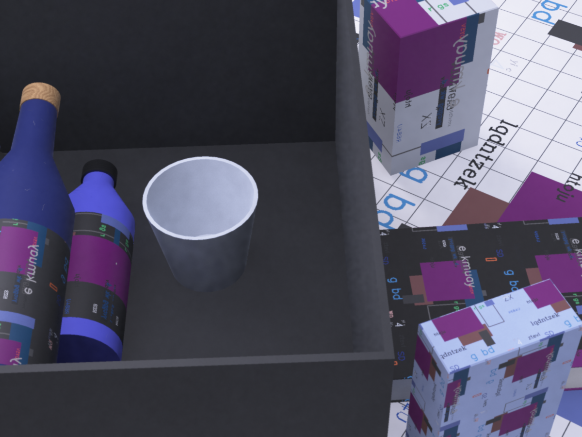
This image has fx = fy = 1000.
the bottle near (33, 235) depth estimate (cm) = 67.9
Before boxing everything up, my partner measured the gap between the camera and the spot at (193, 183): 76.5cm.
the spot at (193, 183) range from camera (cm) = 76.5
